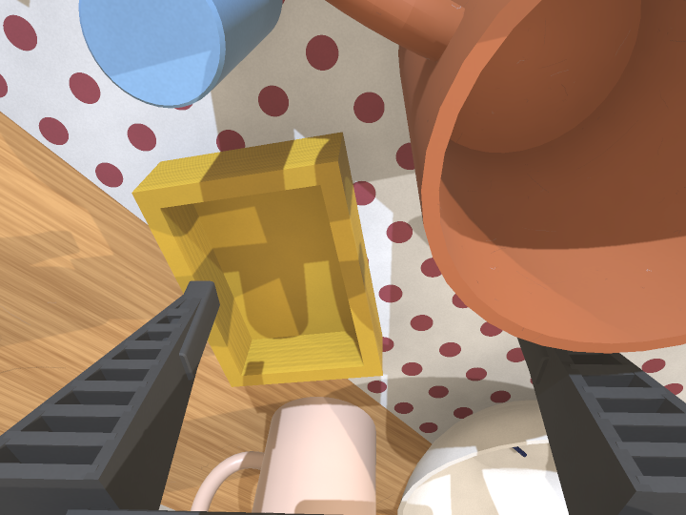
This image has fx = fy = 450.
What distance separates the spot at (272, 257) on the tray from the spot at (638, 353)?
about 200 mm

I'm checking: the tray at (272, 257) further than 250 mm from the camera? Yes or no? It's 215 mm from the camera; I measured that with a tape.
no

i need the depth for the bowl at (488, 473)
about 311 mm

